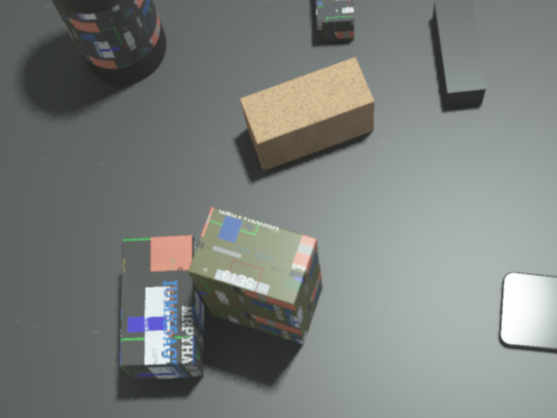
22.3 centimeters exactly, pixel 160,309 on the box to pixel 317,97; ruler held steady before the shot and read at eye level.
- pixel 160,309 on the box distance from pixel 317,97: 22.3 centimeters
